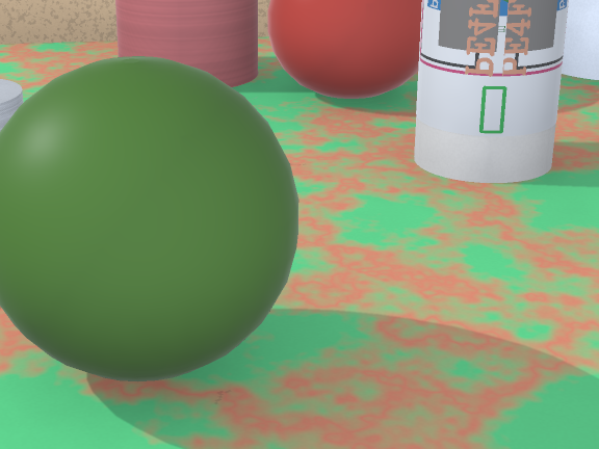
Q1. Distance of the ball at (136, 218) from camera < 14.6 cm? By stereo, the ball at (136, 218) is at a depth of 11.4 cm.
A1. yes

